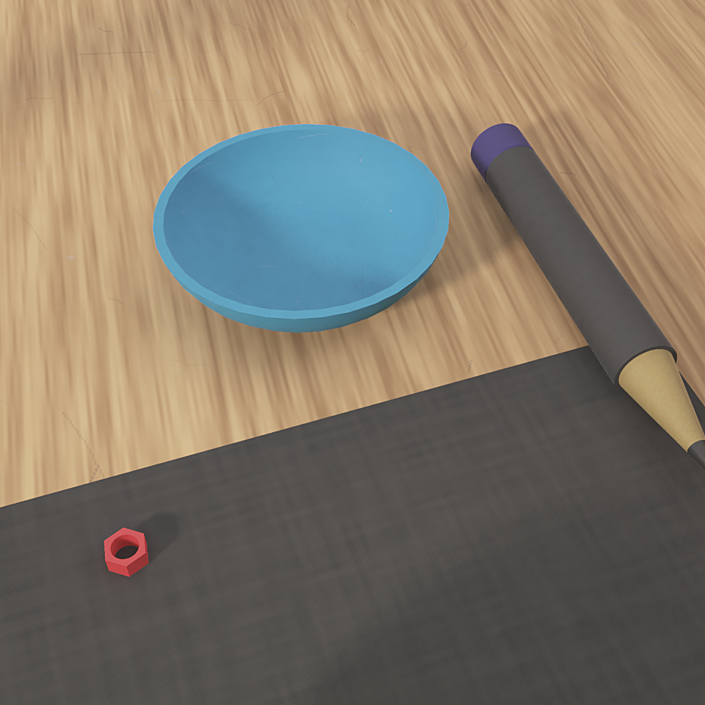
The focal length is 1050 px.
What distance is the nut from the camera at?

Measured from the camera, the nut is 26 centimetres away.

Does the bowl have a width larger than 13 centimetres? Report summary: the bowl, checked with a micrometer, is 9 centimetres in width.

no

